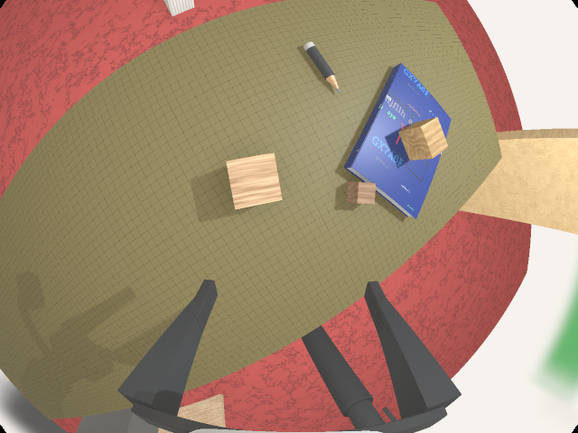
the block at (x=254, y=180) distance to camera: 225mm
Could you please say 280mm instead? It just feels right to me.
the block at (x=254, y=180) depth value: 225mm
